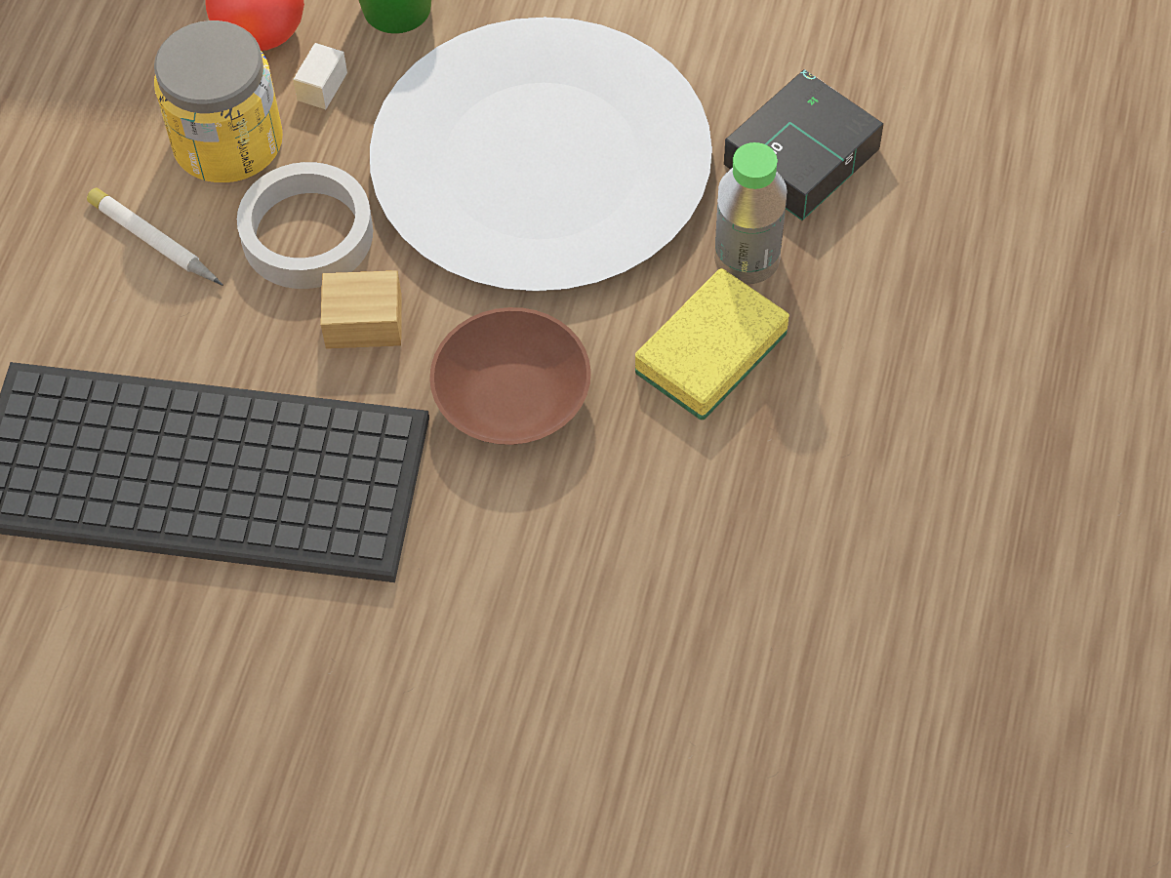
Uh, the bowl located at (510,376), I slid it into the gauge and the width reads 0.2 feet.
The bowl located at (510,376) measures 0.2 feet across.
